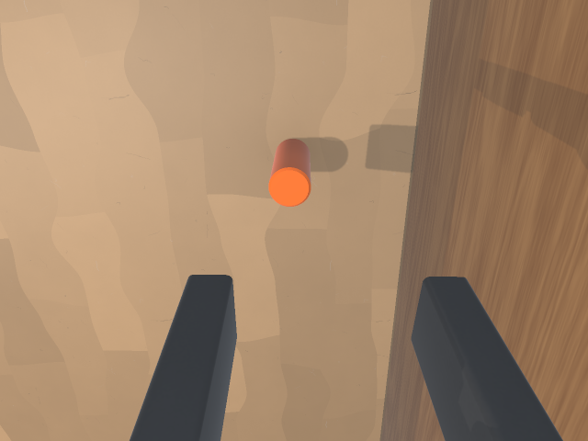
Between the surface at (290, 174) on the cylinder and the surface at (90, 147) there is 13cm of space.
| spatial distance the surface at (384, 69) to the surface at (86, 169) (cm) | 18 |
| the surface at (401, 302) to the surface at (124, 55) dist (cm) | 85 |
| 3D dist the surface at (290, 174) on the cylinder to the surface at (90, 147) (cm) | 13 |
